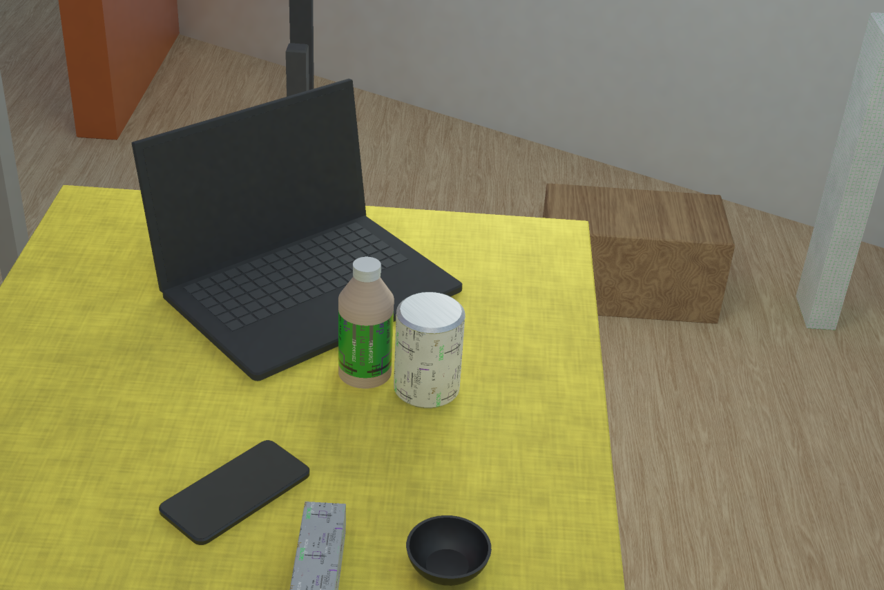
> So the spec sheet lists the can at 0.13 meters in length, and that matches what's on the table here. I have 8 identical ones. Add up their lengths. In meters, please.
It works out to 1.04 meters.
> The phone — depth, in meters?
1.23 meters.
